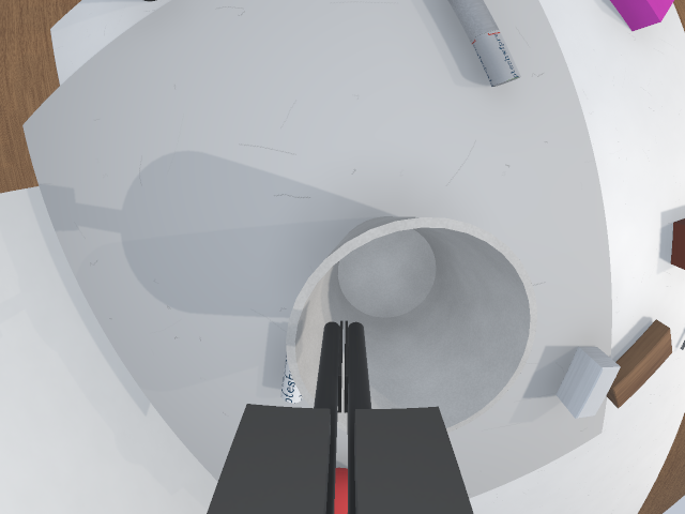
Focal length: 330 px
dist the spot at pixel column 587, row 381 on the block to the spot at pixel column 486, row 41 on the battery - 9 inches
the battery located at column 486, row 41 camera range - 5 inches
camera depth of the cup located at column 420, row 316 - 7 inches
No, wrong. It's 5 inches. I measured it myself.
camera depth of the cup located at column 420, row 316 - 5 inches
